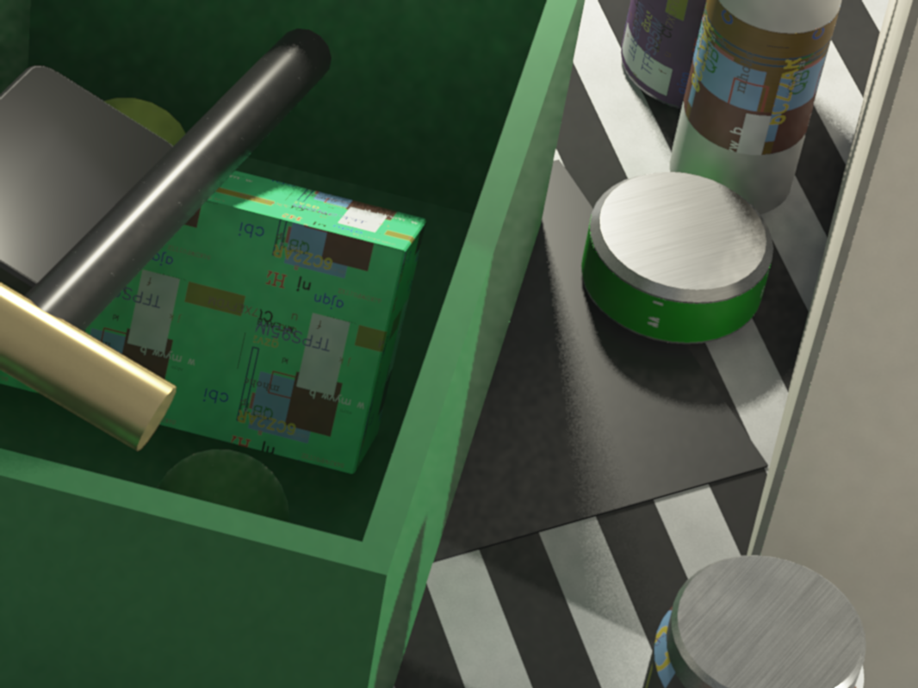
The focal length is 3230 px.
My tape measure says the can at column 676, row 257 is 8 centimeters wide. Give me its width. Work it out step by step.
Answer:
True size ≈ 8.0 cm (as stated)
Answer: 8.0 cm
